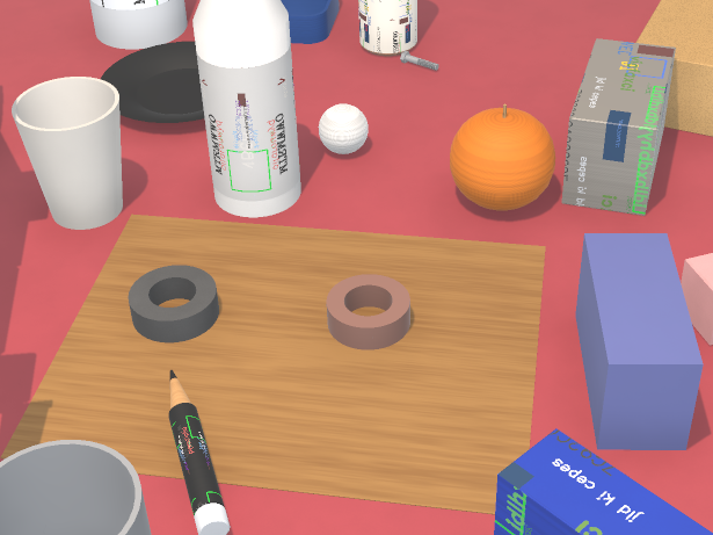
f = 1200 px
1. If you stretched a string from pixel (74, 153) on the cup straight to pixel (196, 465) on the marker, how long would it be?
27.5 centimeters
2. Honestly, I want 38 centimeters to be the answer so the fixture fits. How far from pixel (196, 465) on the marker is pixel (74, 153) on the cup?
27.5 centimeters
